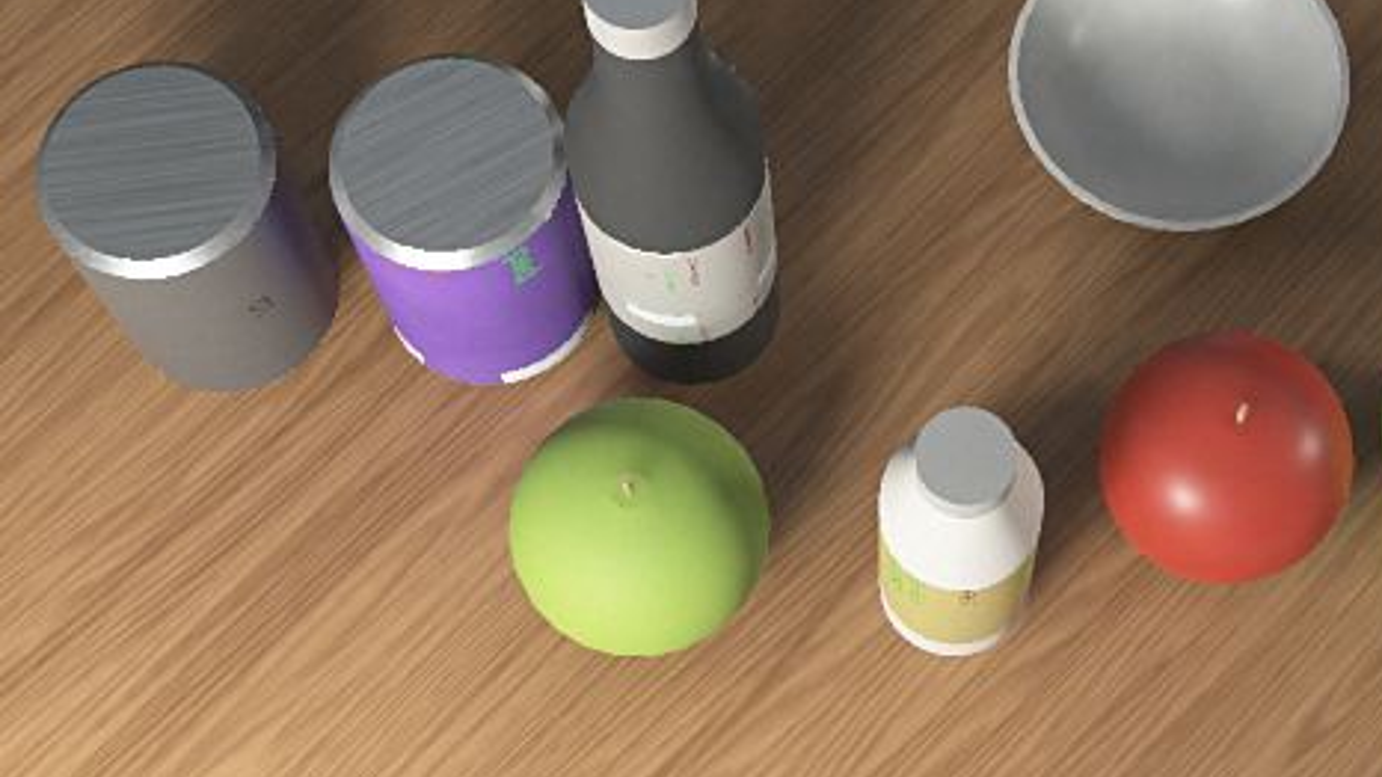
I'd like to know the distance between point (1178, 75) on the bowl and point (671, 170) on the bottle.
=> 252 mm
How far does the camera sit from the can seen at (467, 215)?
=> 806 mm
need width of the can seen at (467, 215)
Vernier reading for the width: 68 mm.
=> 68 mm
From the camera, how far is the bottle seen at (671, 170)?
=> 764 mm
